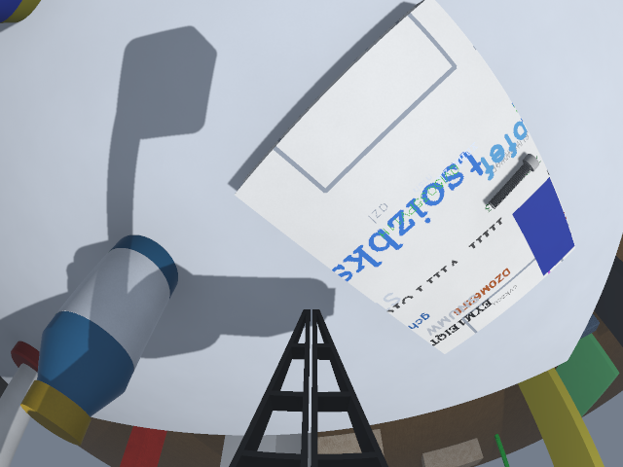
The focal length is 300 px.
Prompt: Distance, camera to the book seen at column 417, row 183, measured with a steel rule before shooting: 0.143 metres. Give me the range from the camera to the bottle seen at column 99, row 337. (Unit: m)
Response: It's 0.113 metres away.

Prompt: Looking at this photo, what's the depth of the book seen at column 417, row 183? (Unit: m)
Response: 0.143 metres.

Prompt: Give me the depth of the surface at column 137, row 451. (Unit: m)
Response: 1.19 metres from the camera.

